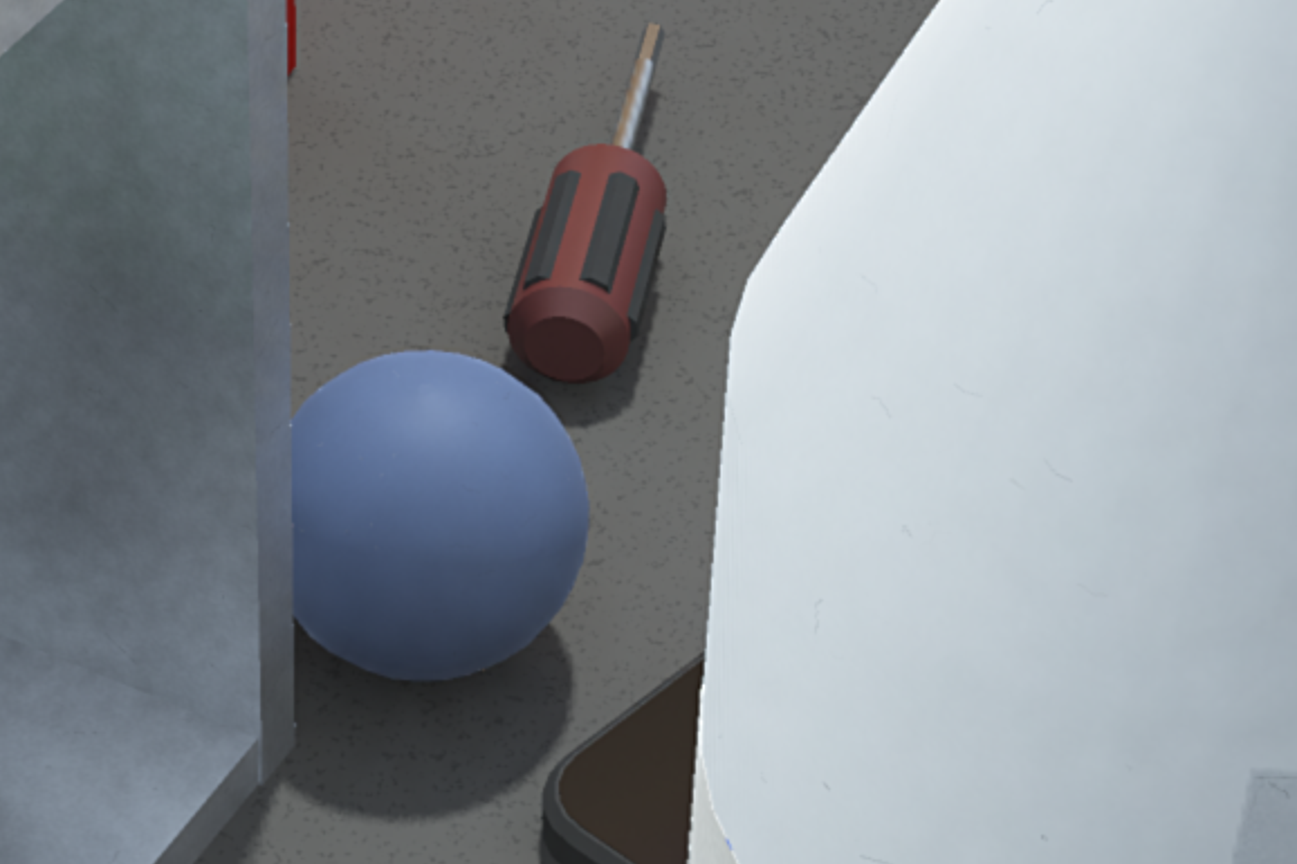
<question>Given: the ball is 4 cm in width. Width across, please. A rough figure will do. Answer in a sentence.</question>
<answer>I'll go with the given 4 cm.</answer>
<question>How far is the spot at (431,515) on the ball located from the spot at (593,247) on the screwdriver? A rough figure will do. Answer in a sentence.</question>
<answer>I get 9 cm.</answer>
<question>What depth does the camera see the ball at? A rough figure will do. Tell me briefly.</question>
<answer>53 cm from the camera.</answer>
